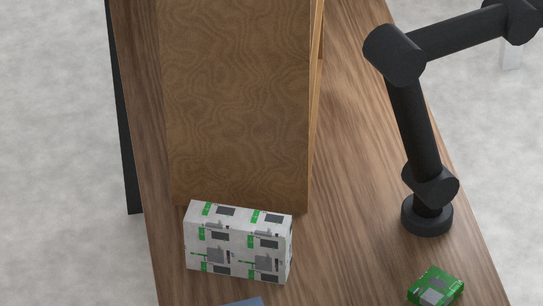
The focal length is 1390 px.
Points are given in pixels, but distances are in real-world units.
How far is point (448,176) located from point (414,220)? The distance is about 0.13 m.
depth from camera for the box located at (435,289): About 2.6 m from the camera.
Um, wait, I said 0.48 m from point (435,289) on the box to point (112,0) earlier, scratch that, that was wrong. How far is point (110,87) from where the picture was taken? 4.25 m from the camera.
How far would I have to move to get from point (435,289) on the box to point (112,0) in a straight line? About 1.17 m.
